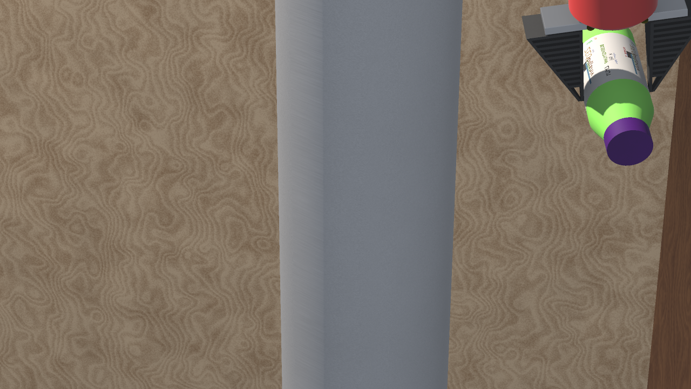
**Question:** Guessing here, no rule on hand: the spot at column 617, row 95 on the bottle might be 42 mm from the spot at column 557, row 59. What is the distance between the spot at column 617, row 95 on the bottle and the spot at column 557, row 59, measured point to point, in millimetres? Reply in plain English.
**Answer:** The distance is about 45 mm.

